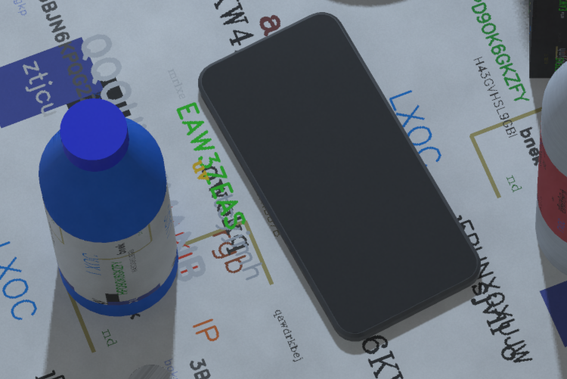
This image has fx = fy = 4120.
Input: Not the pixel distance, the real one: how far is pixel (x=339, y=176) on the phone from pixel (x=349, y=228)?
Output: About 0.03m.
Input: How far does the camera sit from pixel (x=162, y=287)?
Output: 1.96m.
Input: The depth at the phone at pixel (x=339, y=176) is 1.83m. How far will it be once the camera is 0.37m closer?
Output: That comes to 1.46m.
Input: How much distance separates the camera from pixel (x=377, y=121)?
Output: The camera is 1.84m from pixel (x=377, y=121).
